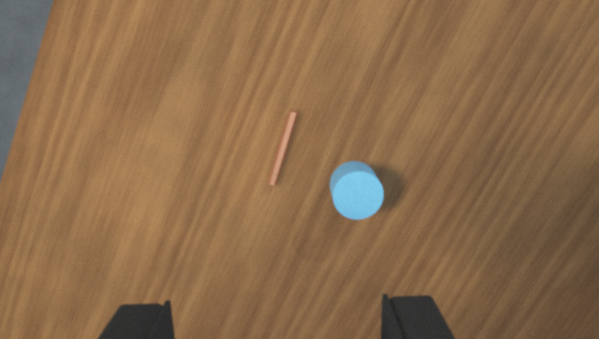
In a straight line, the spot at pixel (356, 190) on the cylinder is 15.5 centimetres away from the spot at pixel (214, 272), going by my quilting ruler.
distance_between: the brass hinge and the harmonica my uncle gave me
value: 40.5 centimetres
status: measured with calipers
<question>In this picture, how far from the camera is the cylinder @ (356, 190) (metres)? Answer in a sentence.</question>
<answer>It's 0.354 metres away.</answer>
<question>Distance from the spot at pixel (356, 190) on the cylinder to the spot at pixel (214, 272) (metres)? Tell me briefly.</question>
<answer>Straight line: 0.155 metres.</answer>
